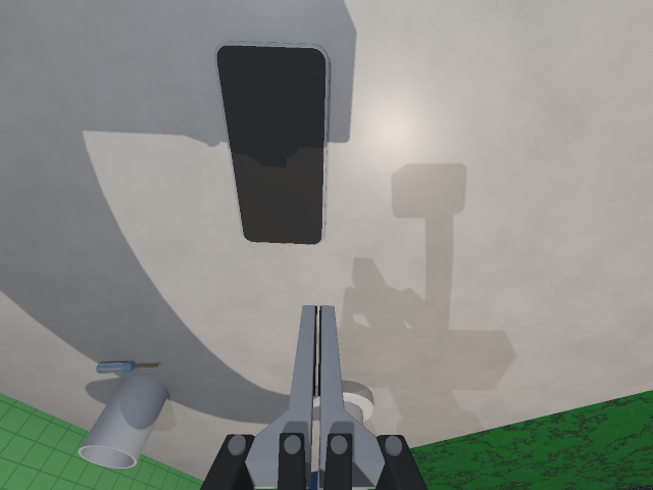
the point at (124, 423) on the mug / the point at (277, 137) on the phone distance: 392 mm
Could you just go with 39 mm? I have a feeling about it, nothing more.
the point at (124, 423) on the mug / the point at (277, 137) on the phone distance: 392 mm
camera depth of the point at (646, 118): 213 mm
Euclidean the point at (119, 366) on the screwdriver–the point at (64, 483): 266 mm
